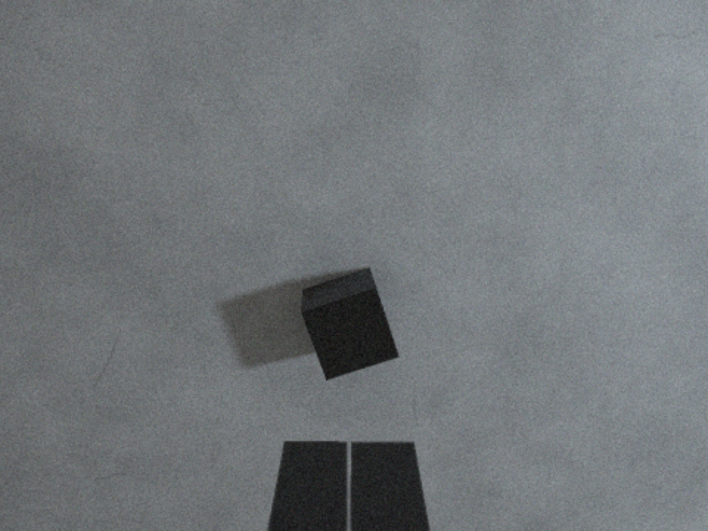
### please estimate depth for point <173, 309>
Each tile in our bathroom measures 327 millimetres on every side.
306 millimetres

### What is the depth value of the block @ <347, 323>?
276 millimetres

